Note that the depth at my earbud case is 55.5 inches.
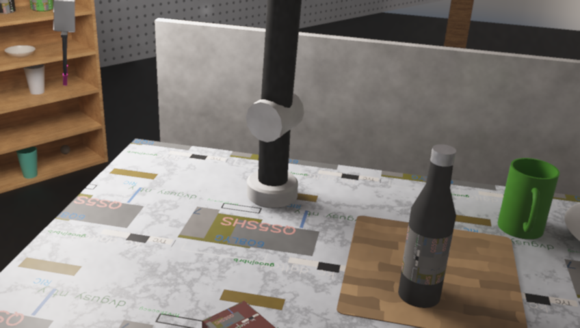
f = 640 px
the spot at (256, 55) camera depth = 55 inches
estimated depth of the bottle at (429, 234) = 33.2 inches
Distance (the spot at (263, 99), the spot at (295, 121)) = 2.8 inches
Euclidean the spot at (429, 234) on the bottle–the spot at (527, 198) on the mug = 11.2 inches
